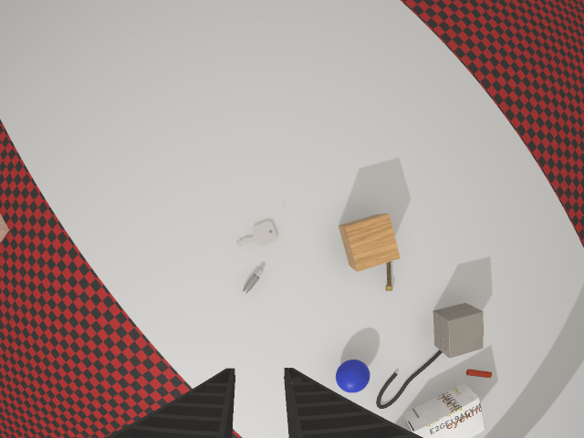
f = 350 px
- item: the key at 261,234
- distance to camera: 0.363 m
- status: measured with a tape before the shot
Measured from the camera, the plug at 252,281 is 0.358 m away.
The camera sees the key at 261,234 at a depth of 0.363 m.
